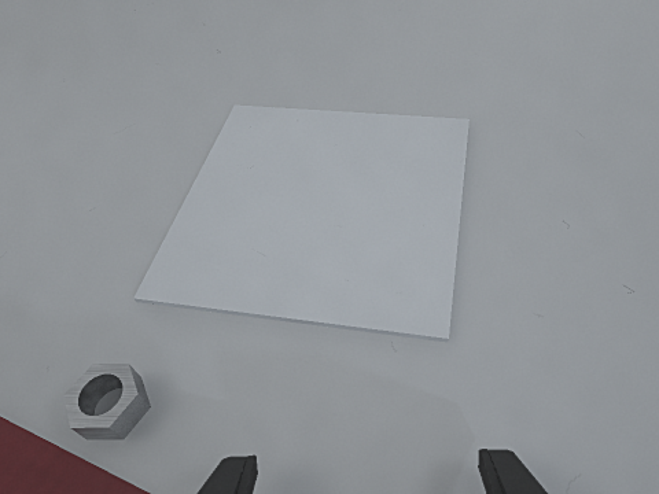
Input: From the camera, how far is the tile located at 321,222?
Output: Approximately 19.9 cm.
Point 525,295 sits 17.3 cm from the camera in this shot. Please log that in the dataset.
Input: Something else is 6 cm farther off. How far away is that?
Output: 23.3 cm.
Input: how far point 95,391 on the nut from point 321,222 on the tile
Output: Approximately 9.2 cm.
